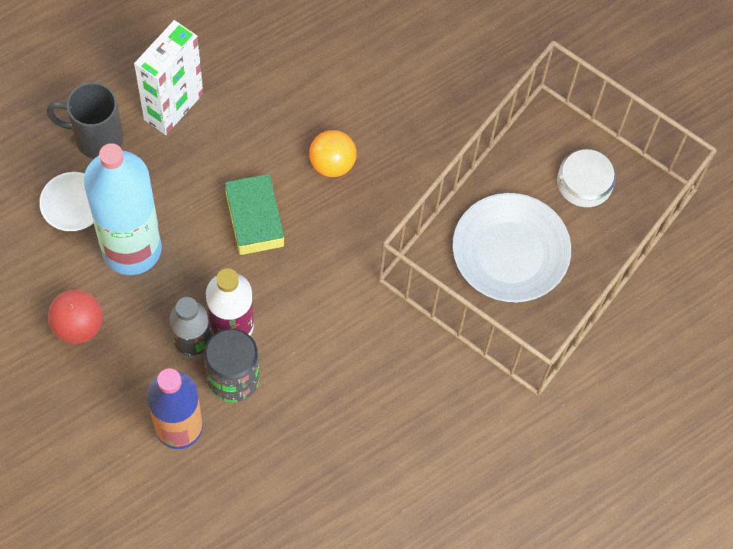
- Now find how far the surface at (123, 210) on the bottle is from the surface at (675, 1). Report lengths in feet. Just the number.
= 3.2
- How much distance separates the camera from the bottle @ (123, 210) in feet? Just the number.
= 7.7
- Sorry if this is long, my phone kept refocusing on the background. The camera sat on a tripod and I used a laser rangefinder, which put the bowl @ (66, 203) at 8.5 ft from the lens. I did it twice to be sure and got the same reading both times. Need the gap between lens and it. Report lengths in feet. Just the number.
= 8.5
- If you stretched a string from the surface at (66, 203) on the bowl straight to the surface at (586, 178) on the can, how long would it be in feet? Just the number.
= 2.5
